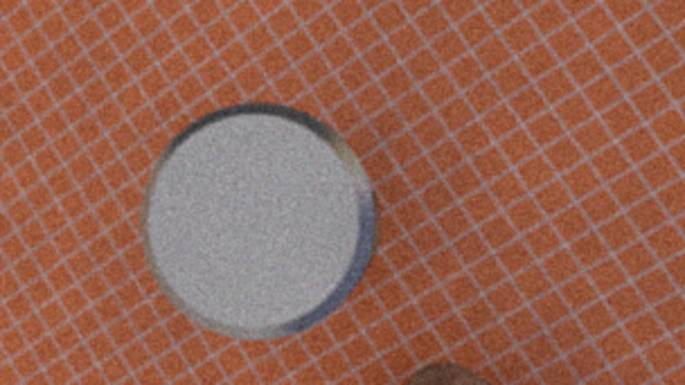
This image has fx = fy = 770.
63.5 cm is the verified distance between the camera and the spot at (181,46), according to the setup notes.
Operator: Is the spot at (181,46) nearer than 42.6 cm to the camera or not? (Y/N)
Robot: N
